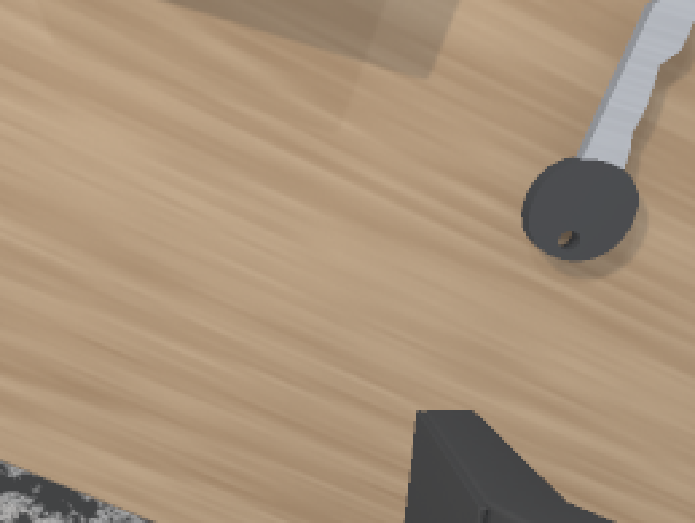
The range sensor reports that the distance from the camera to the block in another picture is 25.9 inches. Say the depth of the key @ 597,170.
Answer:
Measured from the camera, the key @ 597,170 is 6.1 inches away.
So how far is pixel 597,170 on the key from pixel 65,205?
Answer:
Pixel 597,170 on the key and pixel 65,205 are 4 inches apart.
